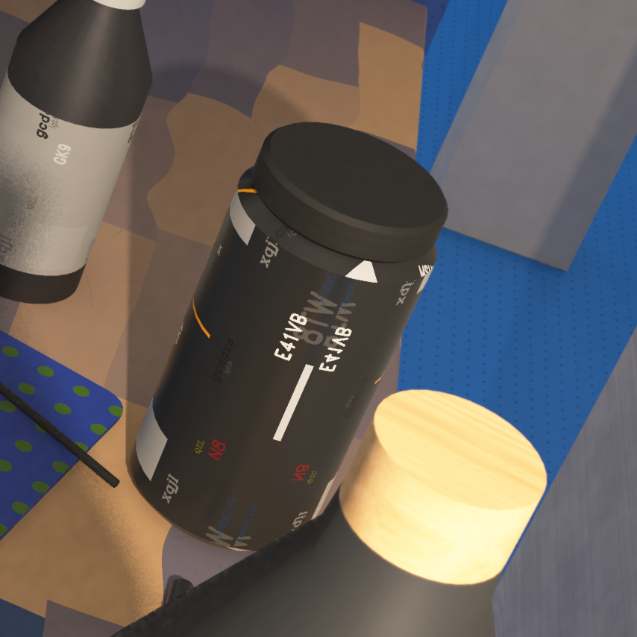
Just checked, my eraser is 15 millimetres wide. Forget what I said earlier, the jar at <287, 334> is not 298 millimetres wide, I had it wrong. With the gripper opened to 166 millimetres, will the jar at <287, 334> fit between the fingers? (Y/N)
Y
